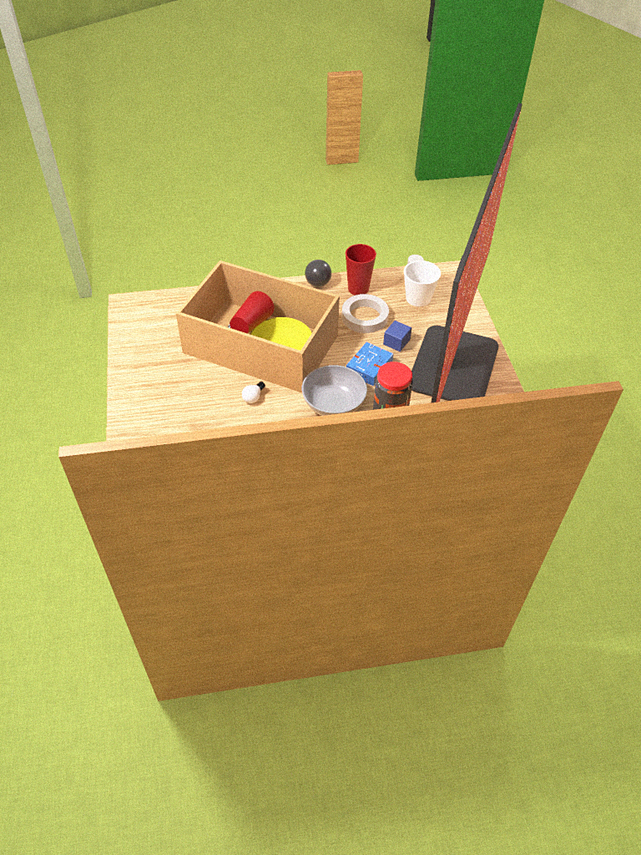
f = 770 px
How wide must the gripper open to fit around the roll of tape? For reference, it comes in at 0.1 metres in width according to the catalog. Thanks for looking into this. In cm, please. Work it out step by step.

True span = 10.0 cm, as given
Answer: 10.0 cm
